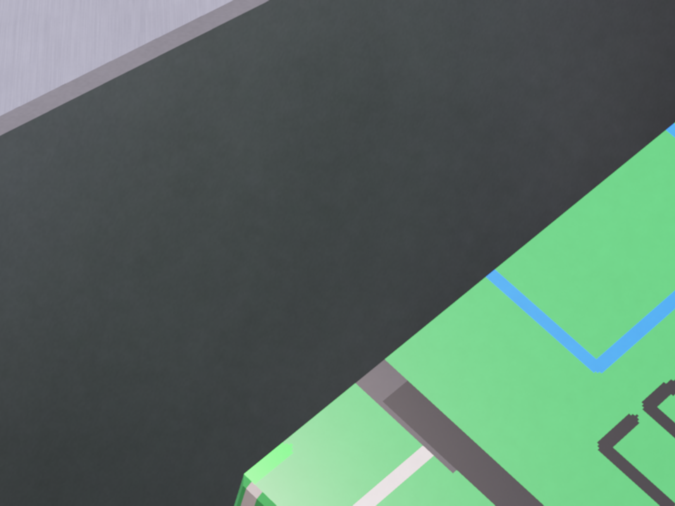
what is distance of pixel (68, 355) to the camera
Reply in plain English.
The depth is 0.396m.
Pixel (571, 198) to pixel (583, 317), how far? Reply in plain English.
About 0.196m apart.
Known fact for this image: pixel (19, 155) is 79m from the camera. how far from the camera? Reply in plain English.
Roughly 0.369m. The 79m figure must have the wrong number or unit.
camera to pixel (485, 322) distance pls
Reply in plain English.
Looks like 0.298m.
